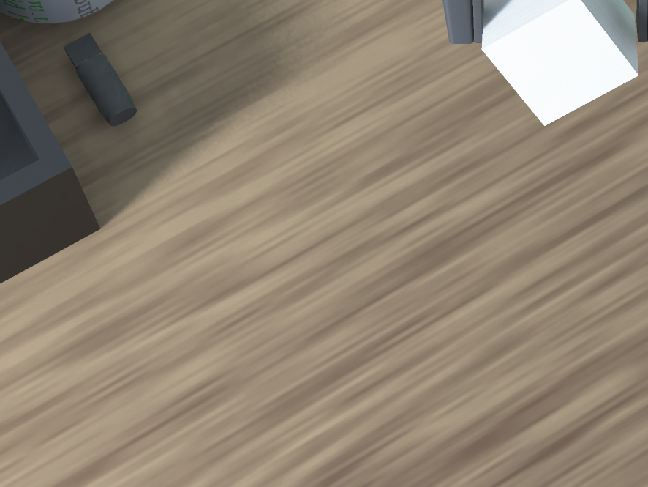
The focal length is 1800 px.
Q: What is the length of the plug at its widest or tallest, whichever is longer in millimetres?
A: 45 millimeters.
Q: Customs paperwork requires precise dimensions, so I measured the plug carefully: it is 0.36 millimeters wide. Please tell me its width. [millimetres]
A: About 15 millimeters, going by the photo. Is 0.36 millimeters a typo?
